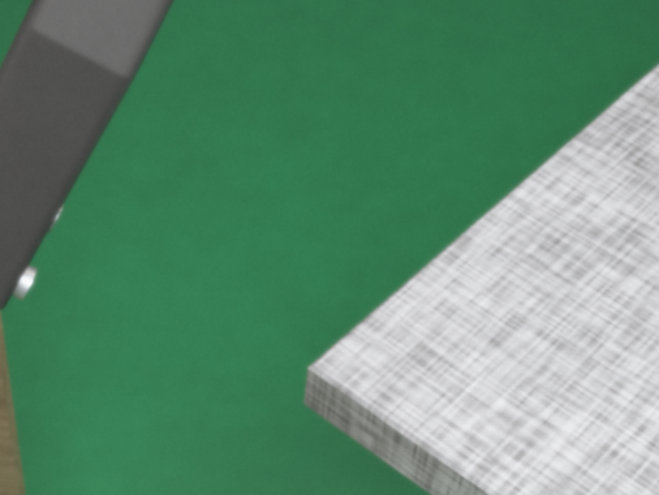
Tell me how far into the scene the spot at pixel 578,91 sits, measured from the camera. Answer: about 1908 mm
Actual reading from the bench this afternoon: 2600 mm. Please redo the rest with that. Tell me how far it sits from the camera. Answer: 2600 mm
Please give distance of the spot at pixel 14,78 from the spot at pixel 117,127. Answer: about 2259 mm
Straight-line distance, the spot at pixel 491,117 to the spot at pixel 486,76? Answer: about 112 mm
